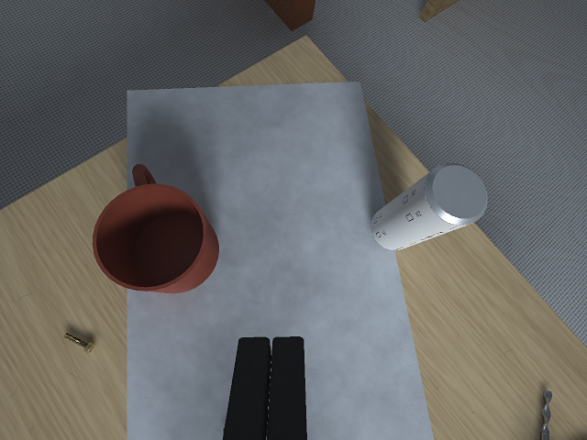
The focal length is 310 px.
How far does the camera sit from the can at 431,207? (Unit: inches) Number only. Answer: 9.7
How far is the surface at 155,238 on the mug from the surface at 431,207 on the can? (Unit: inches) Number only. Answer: 10.9
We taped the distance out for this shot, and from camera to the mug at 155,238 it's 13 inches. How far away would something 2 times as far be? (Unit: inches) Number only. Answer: 26
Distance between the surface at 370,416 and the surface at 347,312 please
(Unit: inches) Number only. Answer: 4
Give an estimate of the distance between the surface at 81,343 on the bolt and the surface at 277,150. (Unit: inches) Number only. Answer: 11.1
